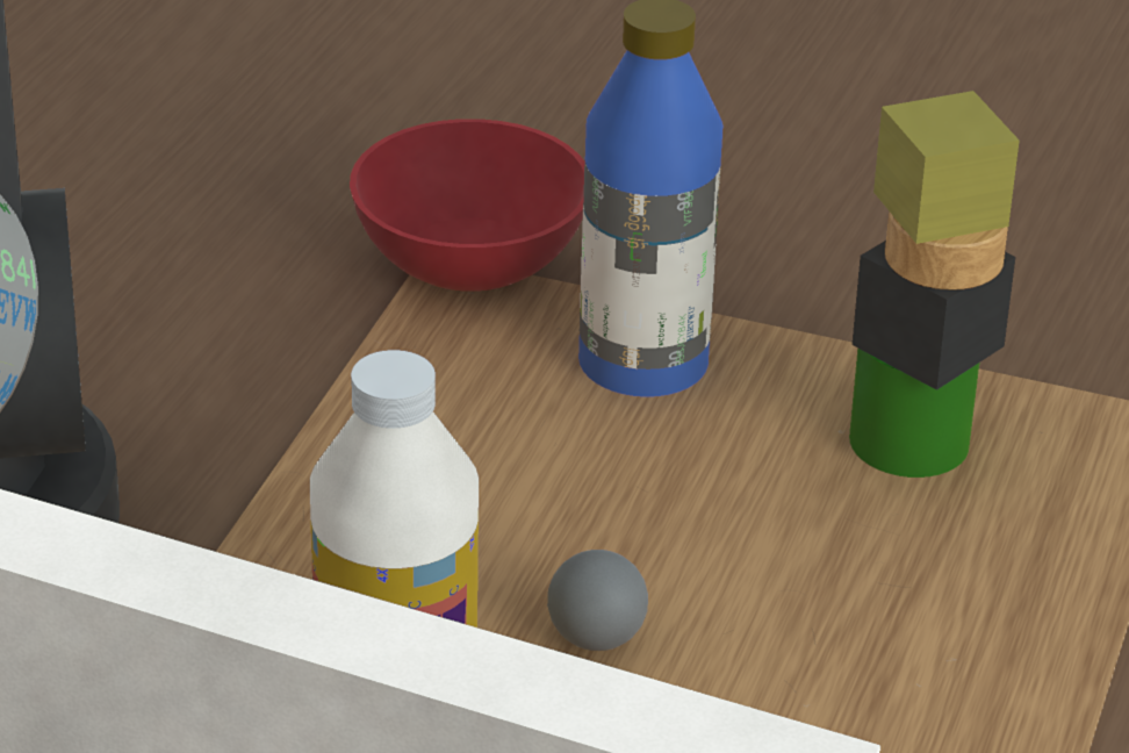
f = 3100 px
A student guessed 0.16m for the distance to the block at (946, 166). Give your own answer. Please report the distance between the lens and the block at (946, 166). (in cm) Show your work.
Real span ≈ 6.0 cm
Edges: (875, 179), (1017, 154)
Span in pixels = sqrt((1017 - 875)^2 + (179 - 154)^2) = 144 px
Depth = focal length * real span / span in pixels = 3100 * 6.0 / 144 = 129.2 cm
